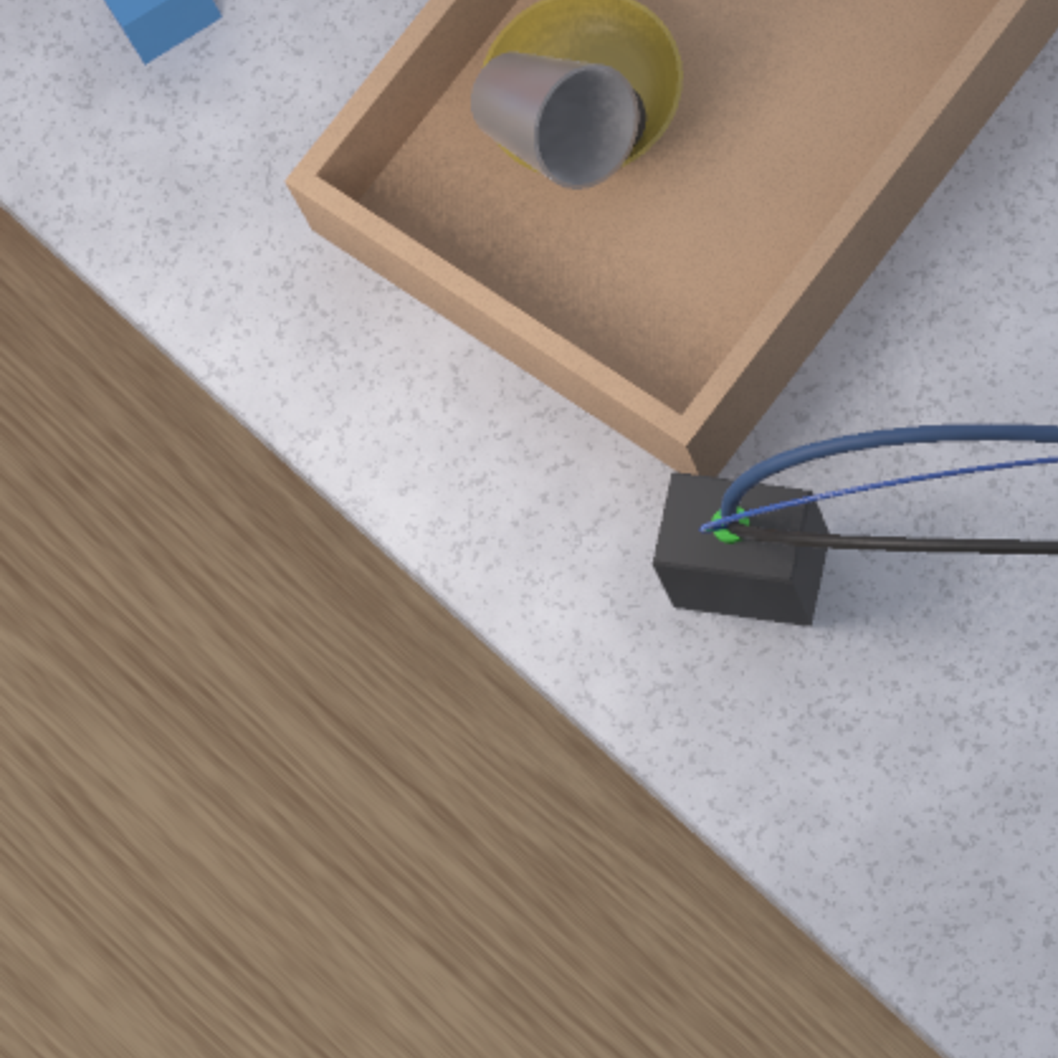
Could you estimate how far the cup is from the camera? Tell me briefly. About 3.37 m from the camera.
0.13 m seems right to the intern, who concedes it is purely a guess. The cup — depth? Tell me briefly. Roughly 3.37 m.
